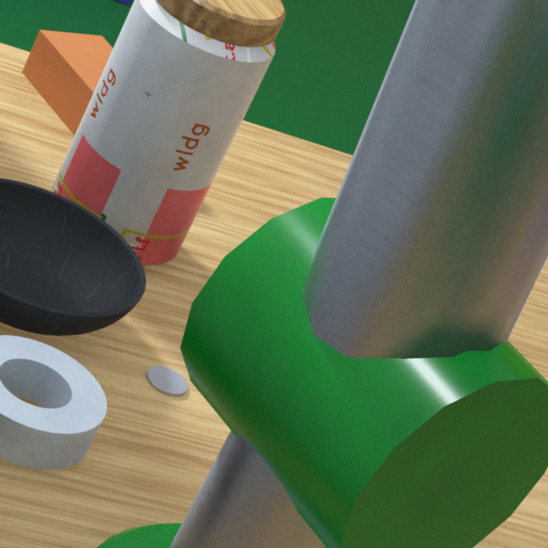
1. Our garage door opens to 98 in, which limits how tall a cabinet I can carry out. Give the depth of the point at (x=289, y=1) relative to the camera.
Roughly 132.1 in.
